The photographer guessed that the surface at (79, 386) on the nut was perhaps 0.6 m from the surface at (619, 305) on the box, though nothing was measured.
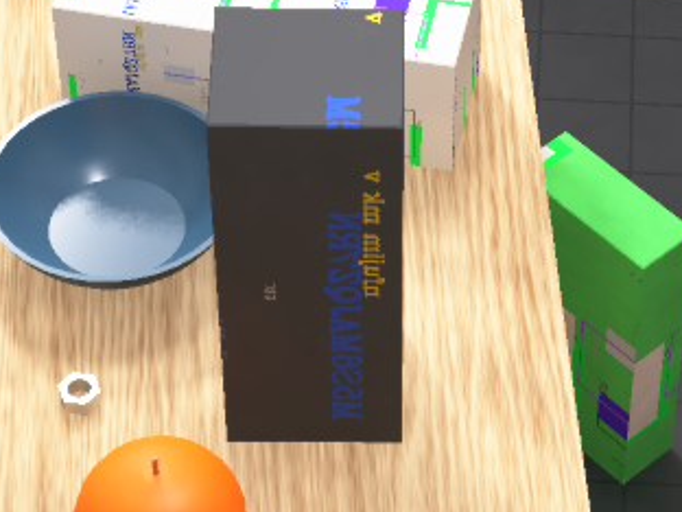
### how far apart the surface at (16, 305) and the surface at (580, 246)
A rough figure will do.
about 0.3 m

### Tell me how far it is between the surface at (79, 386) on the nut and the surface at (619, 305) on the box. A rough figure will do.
about 0.4 m

